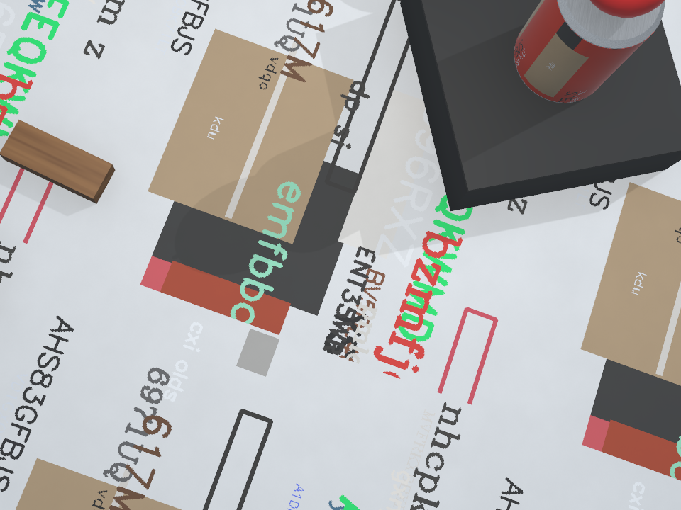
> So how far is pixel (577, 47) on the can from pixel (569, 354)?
Approx. 25 cm
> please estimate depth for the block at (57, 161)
Approx. 71.1 cm
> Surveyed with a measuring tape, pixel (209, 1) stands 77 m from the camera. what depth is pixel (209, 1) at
Roughly 76.6 cm. The 77 m figure must have the wrong number or unit.
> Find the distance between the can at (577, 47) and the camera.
Approx. 61.9 cm
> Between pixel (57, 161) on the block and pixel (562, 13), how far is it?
Approx. 38.8 cm
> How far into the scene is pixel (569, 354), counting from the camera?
Approx. 73.7 cm
